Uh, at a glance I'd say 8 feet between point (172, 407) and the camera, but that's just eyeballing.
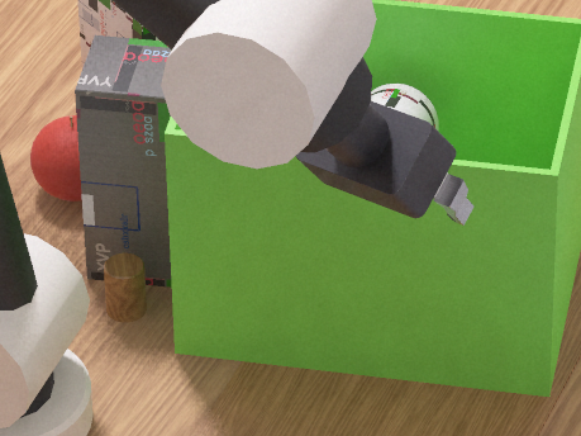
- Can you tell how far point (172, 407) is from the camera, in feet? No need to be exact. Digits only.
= 9
